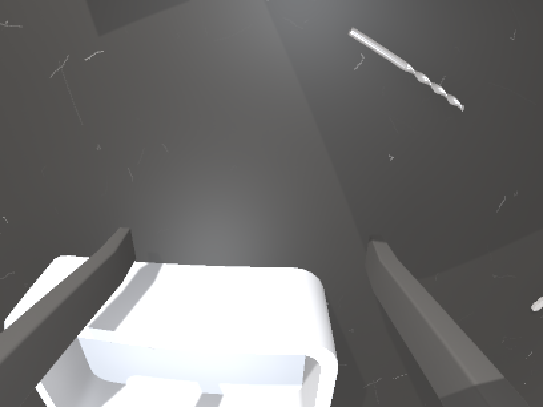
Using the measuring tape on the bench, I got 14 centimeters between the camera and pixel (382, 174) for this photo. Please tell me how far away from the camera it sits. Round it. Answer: 14 centimeters.
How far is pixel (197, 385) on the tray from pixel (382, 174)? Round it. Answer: Around 15 centimeters.
